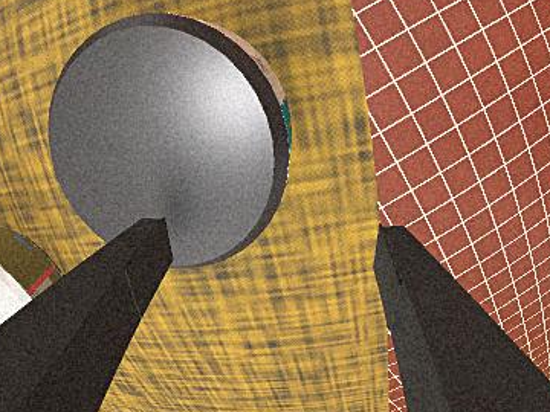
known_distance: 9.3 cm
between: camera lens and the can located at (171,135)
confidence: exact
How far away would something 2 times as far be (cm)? 18.6
